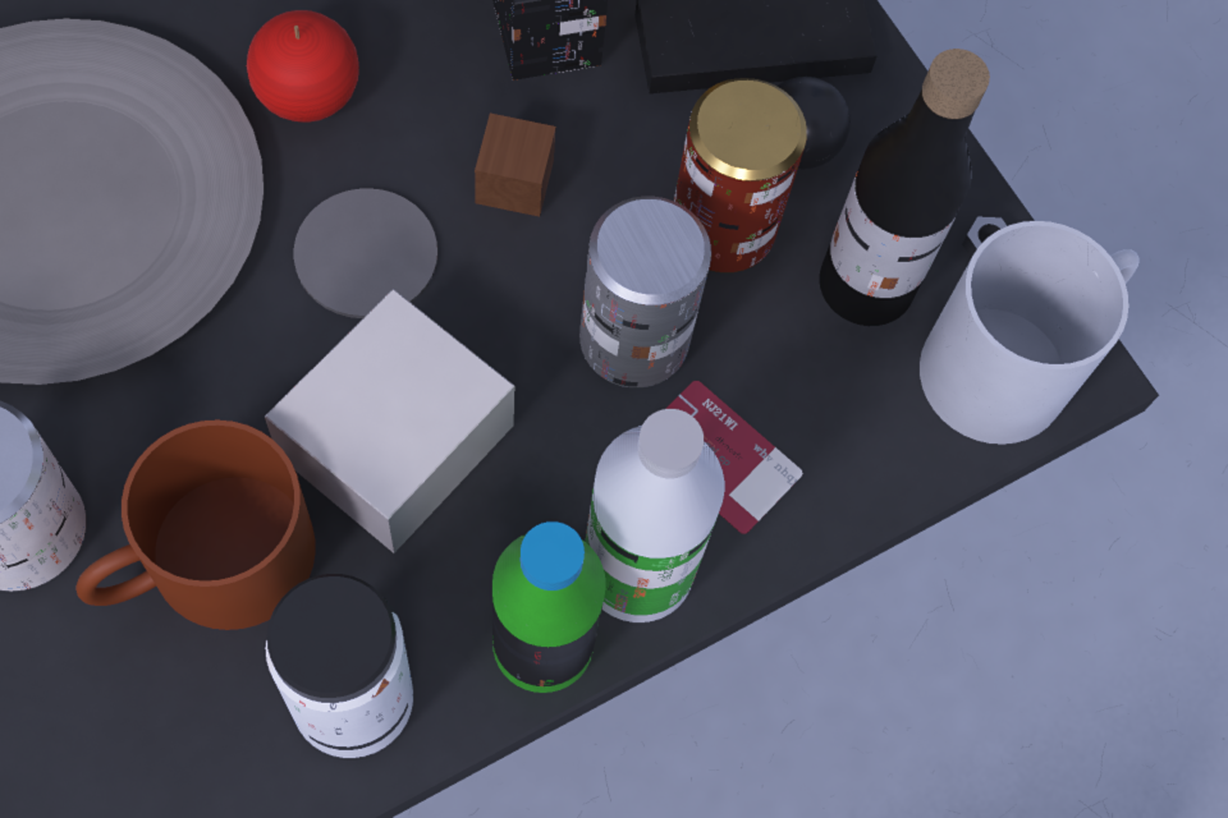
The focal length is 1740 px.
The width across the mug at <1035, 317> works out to 9 centimetres.
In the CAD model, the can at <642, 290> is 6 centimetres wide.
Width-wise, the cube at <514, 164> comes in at 4 centimetres.
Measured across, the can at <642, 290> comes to 6 centimetres.
